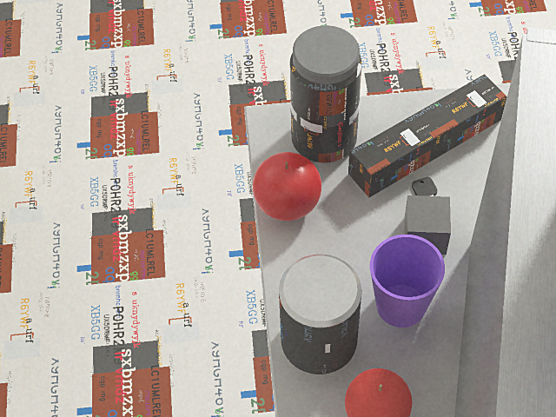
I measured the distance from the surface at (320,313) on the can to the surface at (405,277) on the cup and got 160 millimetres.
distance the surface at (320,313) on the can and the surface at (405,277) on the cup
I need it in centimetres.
16 cm
